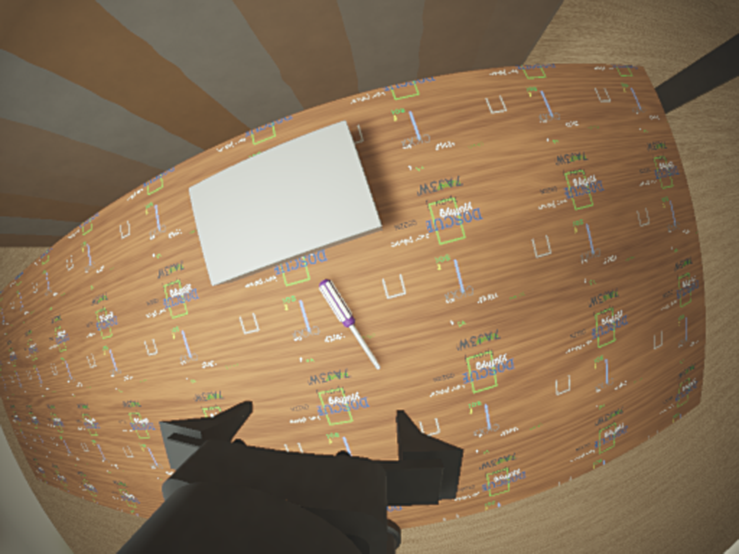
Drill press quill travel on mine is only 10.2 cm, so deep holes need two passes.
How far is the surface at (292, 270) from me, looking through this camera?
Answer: It's roughly 37 cm from the lens.
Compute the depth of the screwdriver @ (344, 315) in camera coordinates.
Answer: It's about 35.3 cm away.
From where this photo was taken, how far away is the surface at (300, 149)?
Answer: The surface at (300, 149) sits about 31.5 cm away.
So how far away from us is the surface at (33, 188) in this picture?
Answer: About 48.9 cm.
